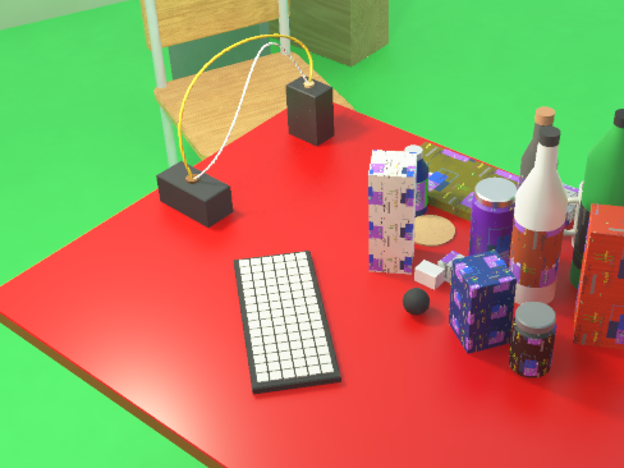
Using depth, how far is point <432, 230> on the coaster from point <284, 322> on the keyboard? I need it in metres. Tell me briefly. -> About 0.34 meters.
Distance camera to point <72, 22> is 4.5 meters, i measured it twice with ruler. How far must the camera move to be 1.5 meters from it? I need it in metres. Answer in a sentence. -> That would be 3 meters.
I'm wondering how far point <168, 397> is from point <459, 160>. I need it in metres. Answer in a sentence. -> I get 0.79 meters.
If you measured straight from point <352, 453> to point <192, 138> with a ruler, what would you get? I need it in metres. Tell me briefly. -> 1.48 meters
